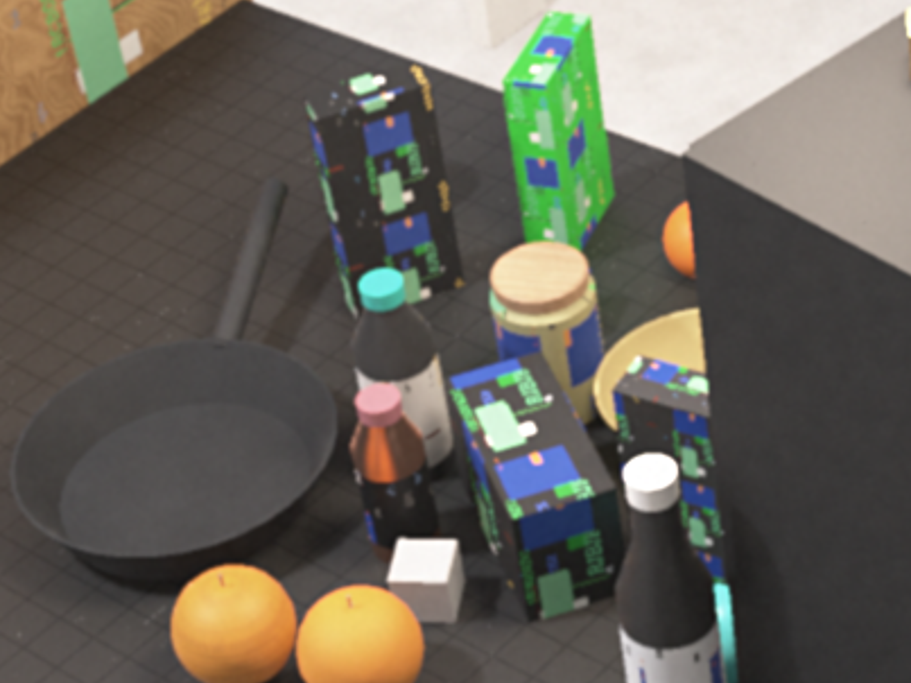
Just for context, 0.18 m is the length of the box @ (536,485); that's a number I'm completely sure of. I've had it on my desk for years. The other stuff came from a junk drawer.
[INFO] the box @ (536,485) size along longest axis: 0.18 m
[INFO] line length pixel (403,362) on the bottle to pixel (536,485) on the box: 0.15 m
